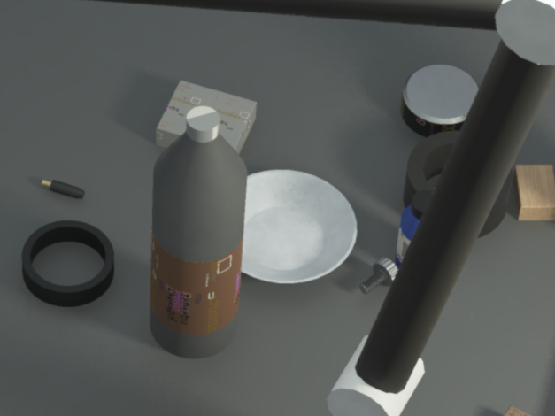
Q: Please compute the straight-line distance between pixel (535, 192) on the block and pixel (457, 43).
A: 0.8 feet
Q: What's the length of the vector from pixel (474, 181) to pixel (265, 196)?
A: 2.2 feet
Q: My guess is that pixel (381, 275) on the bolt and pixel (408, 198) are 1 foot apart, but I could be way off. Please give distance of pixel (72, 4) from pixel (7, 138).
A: 0.7 feet
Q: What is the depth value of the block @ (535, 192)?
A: 9.2 feet
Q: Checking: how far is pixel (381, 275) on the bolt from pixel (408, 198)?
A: 0.3 feet
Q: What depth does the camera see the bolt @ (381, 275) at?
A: 8.9 feet
